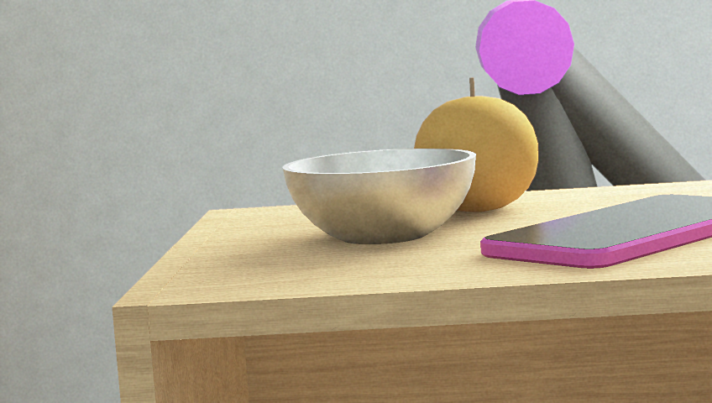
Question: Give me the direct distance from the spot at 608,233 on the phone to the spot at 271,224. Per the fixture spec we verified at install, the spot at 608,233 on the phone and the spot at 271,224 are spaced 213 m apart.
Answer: 213 m can't be right. It looks like about 213 millimetres.

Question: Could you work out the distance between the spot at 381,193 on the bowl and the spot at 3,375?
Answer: 3910 millimetres

